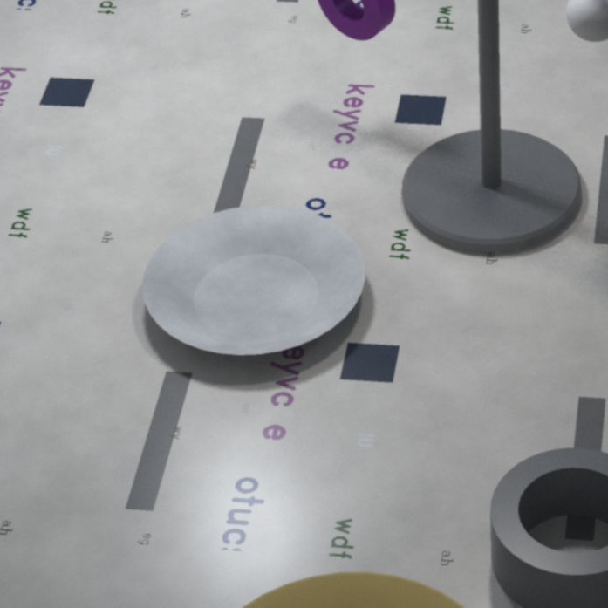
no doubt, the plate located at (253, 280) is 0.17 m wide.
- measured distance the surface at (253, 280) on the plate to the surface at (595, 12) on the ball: 0.35 m
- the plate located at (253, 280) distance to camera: 1.71 m
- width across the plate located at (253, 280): 0.17 m
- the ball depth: 1.57 m
